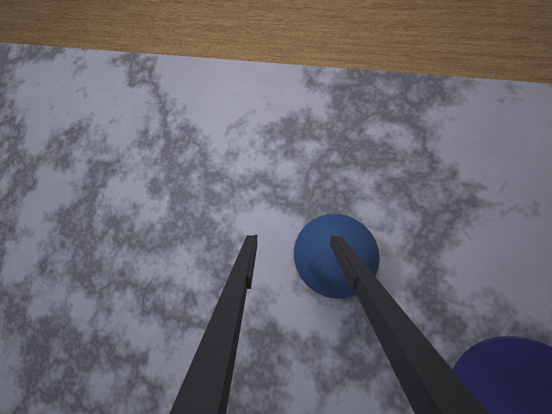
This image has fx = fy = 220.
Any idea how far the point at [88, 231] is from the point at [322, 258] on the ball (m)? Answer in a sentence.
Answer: Measured point to point, the point at [322, 258] on the ball and the point at [88, 231] are 0.241 m apart.
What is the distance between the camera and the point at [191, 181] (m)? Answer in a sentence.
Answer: Seen from the camera, the point at [191, 181] lies at a depth of 0.224 m.
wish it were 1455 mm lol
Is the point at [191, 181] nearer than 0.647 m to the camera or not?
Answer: Yes
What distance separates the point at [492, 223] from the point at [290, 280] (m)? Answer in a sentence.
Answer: A string stretched from the point at [492, 223] to the point at [290, 280] would measure 0.165 m.
